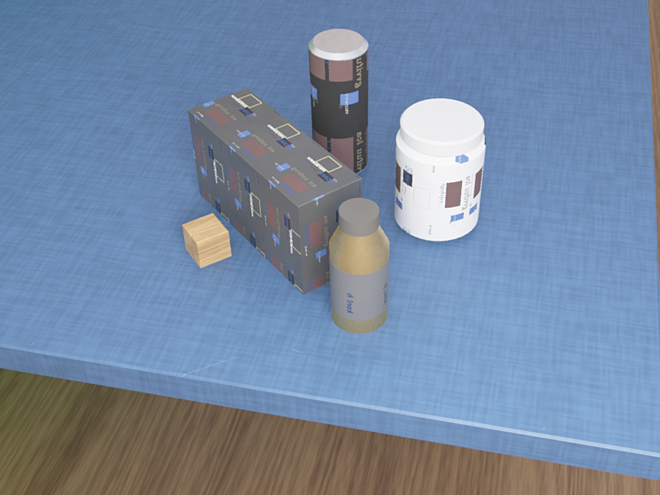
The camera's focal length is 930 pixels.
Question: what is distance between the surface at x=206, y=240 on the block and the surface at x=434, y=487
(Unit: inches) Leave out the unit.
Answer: 30.3

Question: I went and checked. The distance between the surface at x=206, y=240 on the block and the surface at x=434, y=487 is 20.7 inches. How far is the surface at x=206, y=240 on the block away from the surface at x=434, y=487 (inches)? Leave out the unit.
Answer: 20.7

